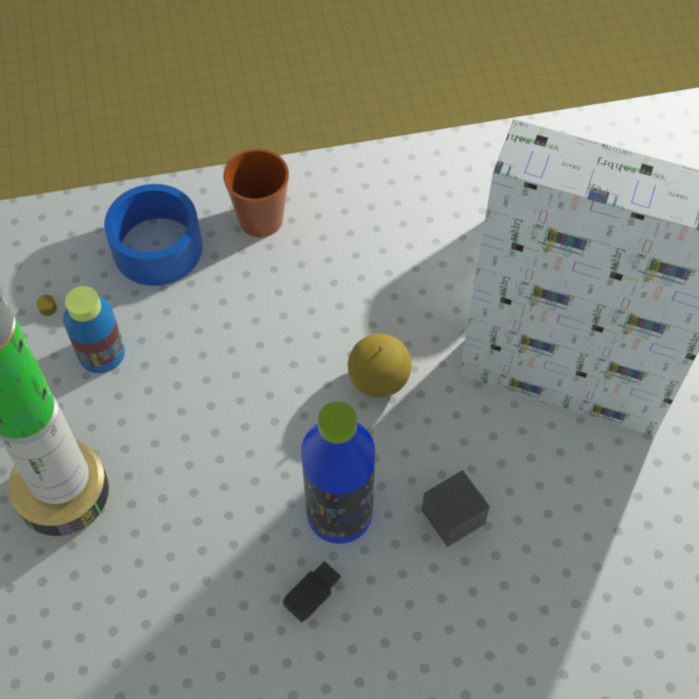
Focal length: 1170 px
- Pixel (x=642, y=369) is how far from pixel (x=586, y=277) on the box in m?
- 0.128 metres
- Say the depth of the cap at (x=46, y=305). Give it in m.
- 1.162 metres
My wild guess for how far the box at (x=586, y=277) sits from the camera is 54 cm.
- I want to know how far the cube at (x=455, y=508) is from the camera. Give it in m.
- 1.022 metres
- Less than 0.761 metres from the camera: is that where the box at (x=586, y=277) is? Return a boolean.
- false
